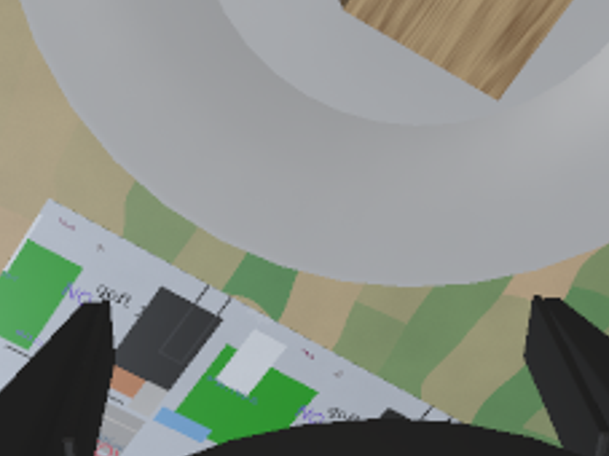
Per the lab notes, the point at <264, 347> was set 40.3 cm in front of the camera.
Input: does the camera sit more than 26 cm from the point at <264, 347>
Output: yes
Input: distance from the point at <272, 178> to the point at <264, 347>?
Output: Straight line: 9.4 cm.
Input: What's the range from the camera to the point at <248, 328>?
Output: 39.7 cm from the camera.
